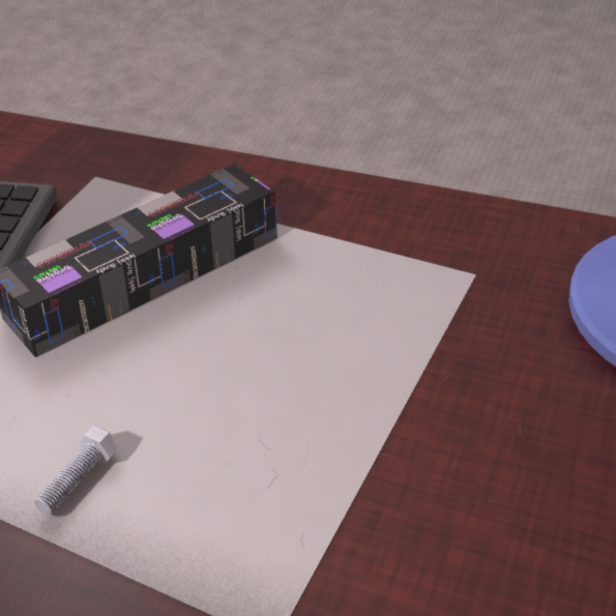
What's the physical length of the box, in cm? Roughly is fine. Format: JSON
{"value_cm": 20}

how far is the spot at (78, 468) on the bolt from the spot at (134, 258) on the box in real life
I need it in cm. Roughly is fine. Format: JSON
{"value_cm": 15}

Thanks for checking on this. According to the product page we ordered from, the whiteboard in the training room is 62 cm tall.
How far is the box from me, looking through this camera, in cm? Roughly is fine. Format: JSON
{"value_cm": 67}

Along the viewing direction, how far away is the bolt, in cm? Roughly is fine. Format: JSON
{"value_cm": 57}

